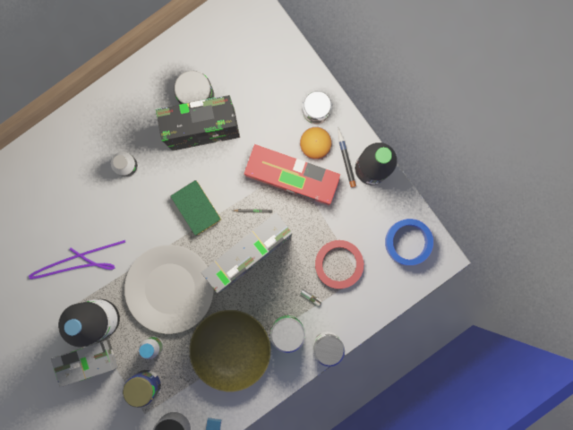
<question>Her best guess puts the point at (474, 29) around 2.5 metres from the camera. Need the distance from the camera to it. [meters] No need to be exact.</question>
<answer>3.3</answer>
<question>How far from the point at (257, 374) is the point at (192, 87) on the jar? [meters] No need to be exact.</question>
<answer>0.6</answer>
